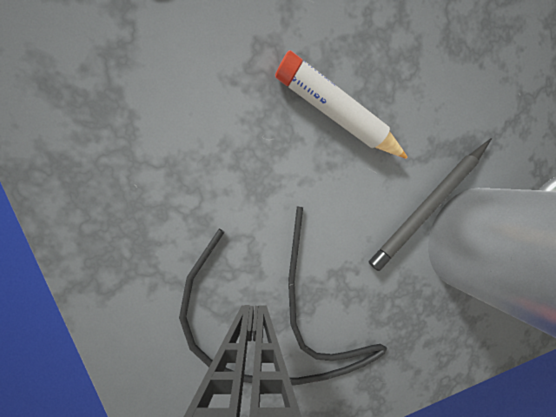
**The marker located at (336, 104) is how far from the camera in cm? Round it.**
14 cm

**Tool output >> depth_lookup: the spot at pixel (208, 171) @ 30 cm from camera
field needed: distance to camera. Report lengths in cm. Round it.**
30 cm

